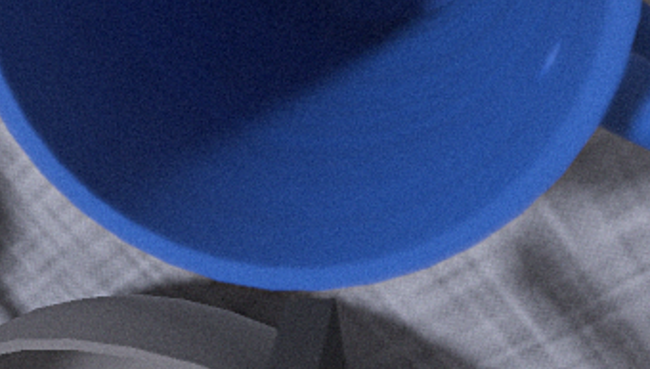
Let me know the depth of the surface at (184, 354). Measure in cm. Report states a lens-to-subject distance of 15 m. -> It looks closer to 15 cm, so I'd double-check that 15 m.
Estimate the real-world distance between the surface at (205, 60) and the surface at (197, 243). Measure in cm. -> 4.4 cm
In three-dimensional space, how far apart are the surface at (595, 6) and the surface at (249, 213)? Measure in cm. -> 4.8 cm
